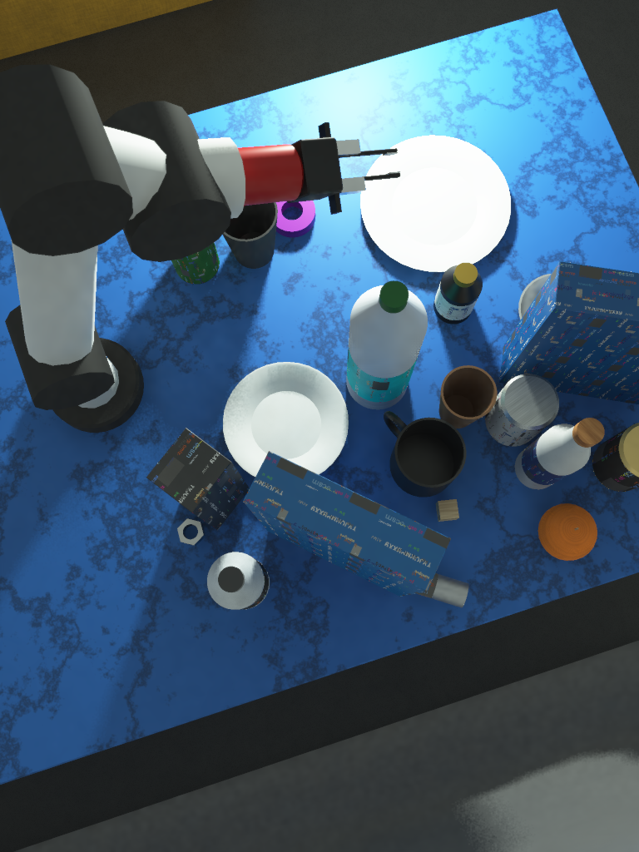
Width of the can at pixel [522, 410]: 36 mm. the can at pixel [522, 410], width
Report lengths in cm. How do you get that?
Actual size ~ 3.6 cm (given)
So the width is 3.6 cm.
